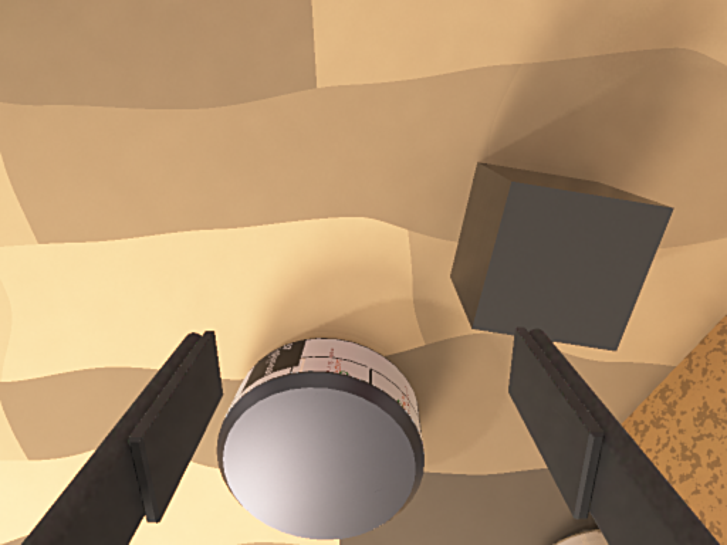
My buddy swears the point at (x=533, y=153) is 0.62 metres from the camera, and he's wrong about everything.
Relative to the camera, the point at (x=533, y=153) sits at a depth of 0.17 metres.
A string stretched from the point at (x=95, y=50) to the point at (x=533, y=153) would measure 0.16 metres.
